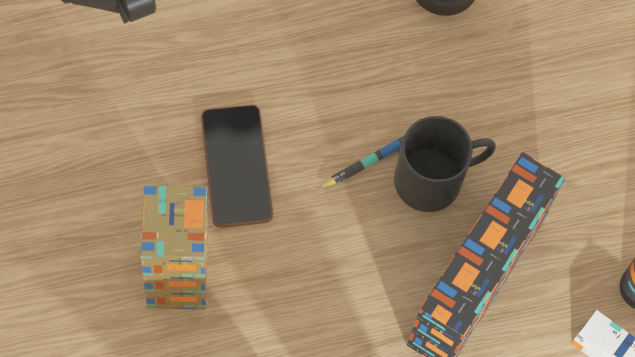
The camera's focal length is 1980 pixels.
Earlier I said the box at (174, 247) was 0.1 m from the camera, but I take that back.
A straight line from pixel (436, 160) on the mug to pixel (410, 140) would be 0.07 m long.
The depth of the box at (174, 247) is 2.14 m.
